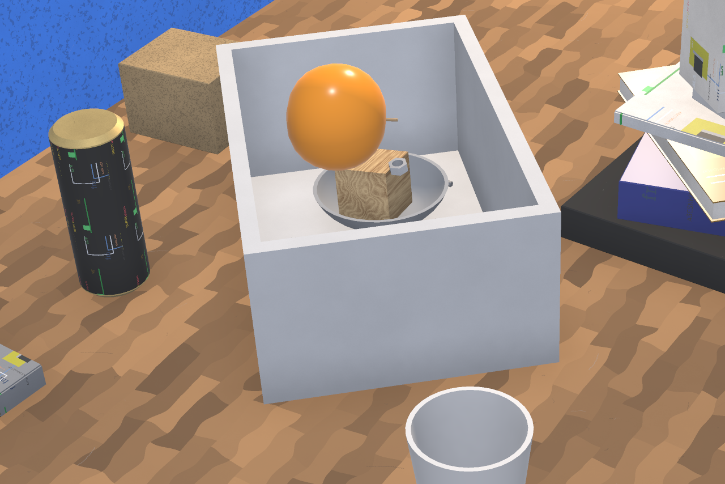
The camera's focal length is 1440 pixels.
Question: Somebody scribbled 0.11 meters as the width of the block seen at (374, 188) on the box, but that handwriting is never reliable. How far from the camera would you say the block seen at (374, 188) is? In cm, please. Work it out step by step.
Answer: Physical span ≈ 5.8 cm
Edges: (336, 187), (410, 181)
Span in the image = sqrt((410 - 336)^2 + (187 - 181)^2) = 74 px
Distance from the camera = focal length * physical span / span in the image = 1440 * 5.8 / 74 = 112.9 cm
